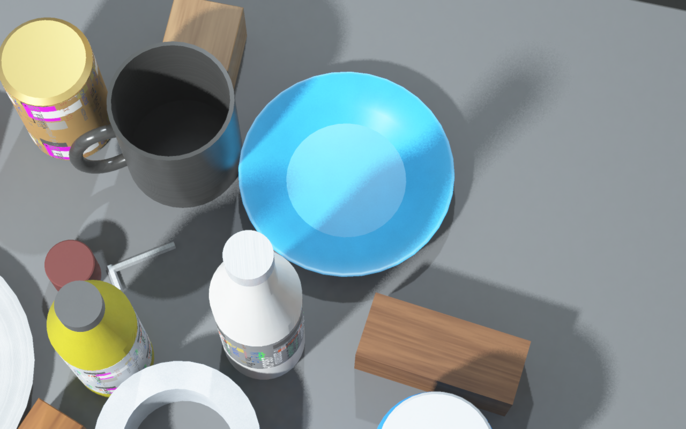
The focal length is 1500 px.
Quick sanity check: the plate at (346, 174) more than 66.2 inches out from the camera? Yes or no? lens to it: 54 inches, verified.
no
